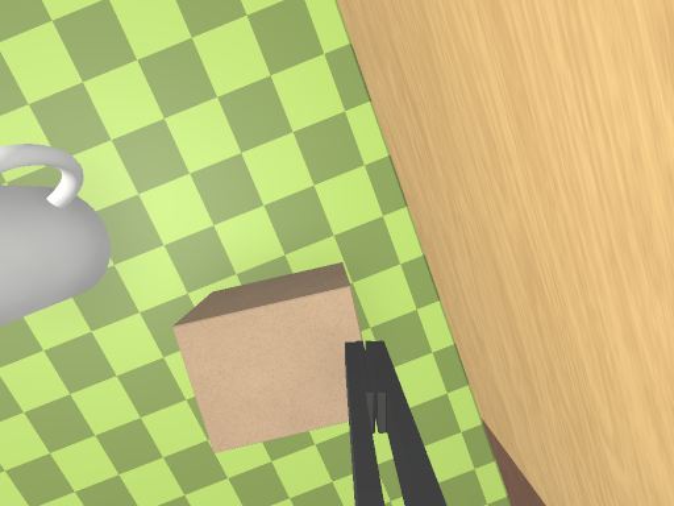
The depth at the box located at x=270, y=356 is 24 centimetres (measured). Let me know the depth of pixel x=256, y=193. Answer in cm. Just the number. 30.8
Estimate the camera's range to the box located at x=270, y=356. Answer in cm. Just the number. 24
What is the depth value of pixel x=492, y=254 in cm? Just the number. 42.5
